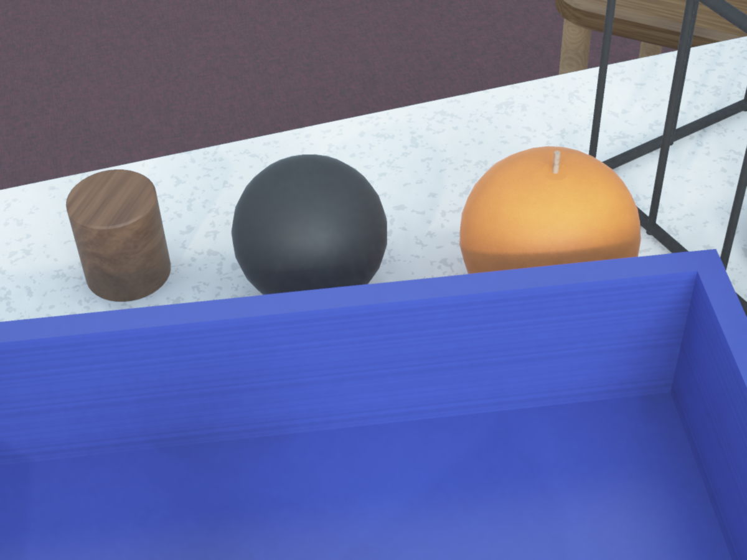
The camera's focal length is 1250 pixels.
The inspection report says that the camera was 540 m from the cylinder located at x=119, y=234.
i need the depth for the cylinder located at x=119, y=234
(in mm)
Roughly 542 mm. The 540 m figure must have the wrong number or unit.

